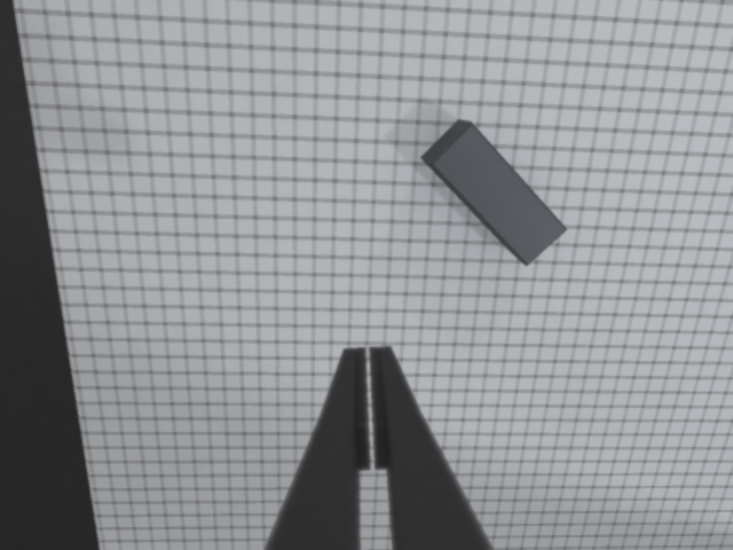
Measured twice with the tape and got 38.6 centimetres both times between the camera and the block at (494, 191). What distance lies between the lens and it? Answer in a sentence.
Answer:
It's 38.6 centimetres.
